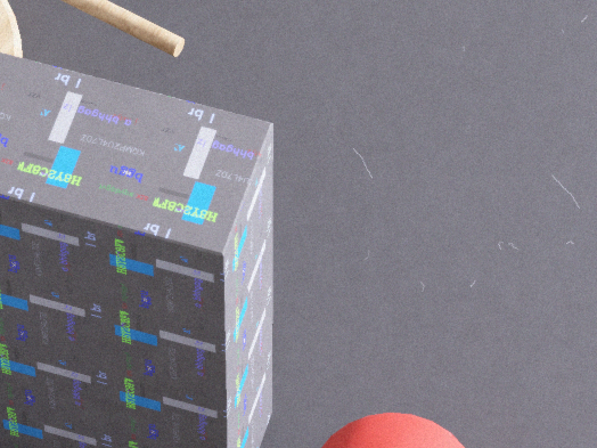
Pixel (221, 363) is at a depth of 1.31 m.
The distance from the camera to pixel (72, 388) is 1.37 m.
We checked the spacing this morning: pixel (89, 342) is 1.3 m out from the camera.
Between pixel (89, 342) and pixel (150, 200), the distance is 0.09 m.
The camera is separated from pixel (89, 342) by 1.3 m.
